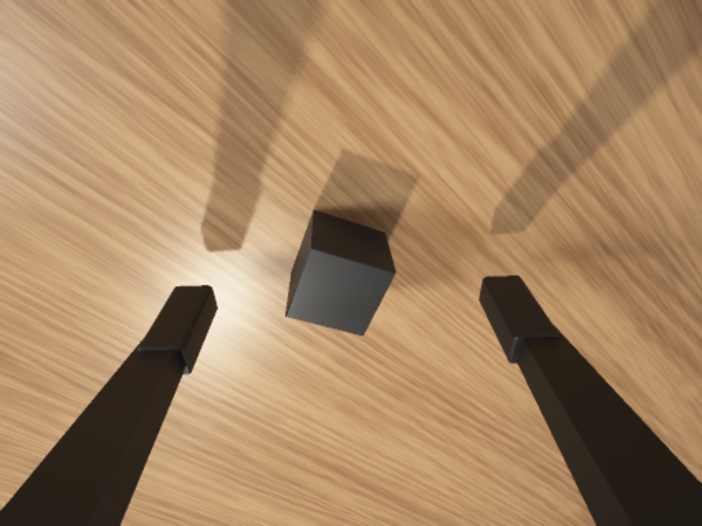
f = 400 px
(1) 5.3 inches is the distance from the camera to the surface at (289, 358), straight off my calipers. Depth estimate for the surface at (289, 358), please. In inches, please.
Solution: 5.3 inches
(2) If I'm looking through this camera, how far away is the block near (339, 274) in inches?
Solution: About 3.6 inches
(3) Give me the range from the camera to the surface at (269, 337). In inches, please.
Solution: About 5.1 inches
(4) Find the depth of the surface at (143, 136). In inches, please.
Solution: About 3.7 inches
